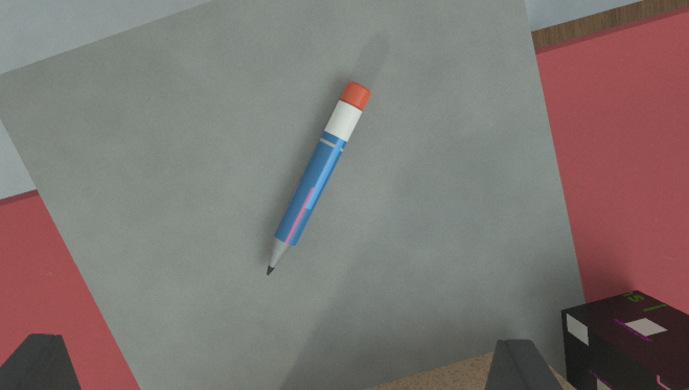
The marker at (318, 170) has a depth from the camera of 8.5 in.
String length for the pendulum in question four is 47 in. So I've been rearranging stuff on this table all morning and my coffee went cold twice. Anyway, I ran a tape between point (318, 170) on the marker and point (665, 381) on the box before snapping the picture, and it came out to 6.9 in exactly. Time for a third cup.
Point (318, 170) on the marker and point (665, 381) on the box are 6.9 in apart.
